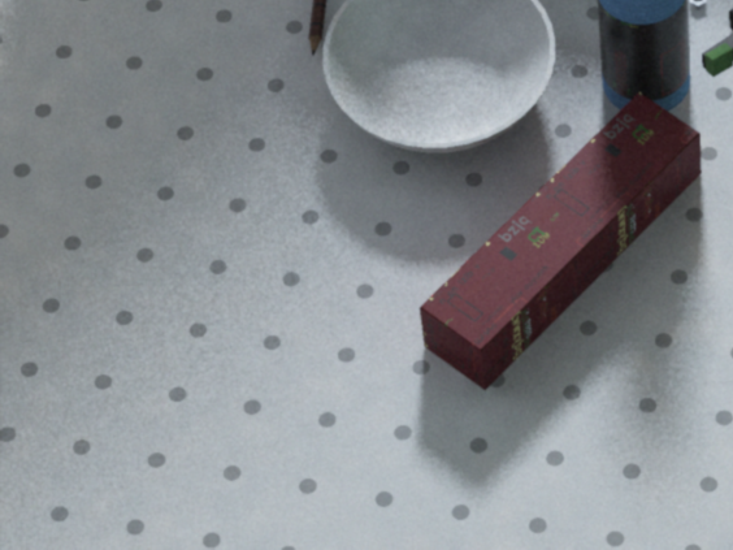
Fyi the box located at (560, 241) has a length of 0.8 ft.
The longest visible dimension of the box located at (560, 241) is 0.8 ft.
